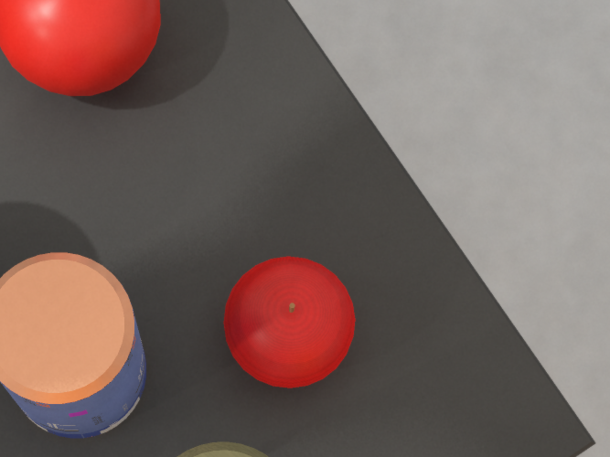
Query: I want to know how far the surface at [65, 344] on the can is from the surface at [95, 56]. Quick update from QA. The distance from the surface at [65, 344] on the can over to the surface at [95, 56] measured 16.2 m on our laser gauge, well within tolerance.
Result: About 16.2 cm, going by the photo. Is 16.2 m a typo?
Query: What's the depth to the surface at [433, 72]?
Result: 165.2 cm
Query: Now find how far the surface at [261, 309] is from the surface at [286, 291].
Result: 1.5 cm
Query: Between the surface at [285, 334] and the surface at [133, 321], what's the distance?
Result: 9.2 cm
